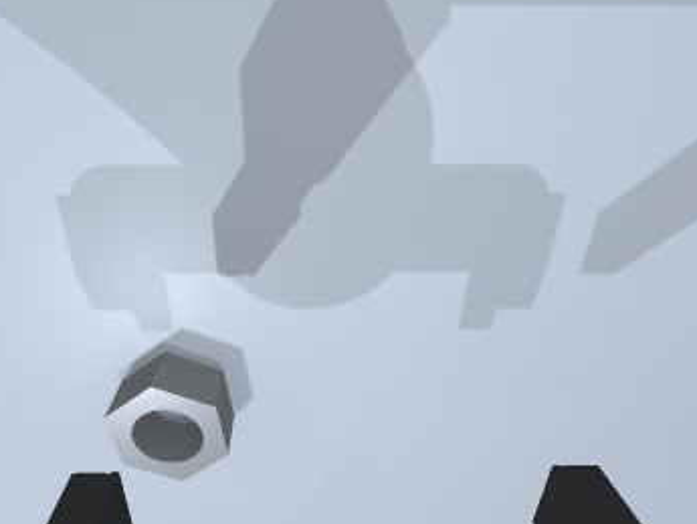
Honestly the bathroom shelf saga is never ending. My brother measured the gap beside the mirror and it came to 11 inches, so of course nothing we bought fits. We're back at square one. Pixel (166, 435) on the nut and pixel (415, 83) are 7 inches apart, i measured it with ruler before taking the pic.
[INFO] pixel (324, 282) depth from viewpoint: 8 inches.
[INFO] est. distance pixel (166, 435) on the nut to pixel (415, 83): 7 inches.
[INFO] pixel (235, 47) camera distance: 6 inches.
